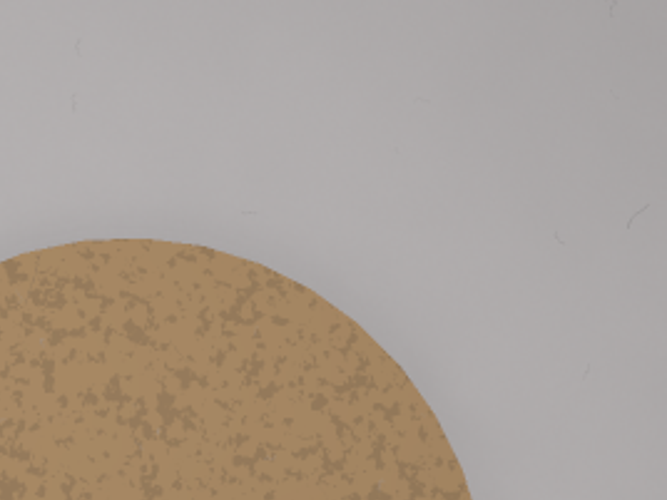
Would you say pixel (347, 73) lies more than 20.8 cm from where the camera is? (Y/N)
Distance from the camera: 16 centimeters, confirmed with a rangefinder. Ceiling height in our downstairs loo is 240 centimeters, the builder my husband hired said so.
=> N.
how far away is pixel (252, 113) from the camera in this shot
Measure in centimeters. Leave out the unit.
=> 15.3
